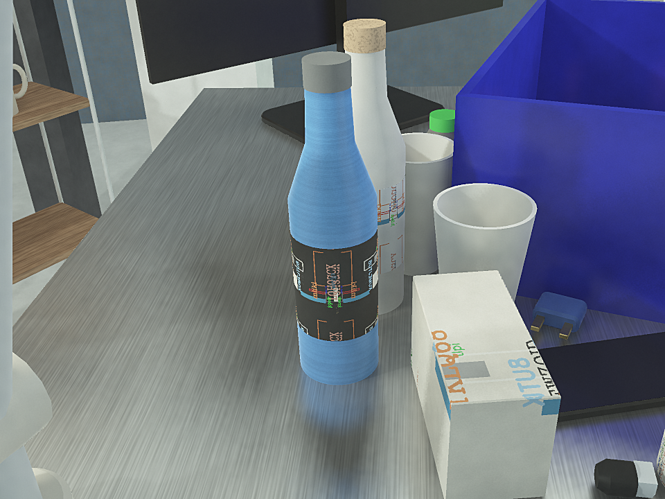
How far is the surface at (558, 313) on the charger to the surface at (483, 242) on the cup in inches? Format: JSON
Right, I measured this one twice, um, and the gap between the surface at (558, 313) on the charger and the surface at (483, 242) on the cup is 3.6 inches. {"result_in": 3.6}
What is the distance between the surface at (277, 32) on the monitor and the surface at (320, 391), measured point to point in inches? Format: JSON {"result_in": 17.7}
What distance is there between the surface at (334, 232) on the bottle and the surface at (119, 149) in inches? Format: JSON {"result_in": 86.3}
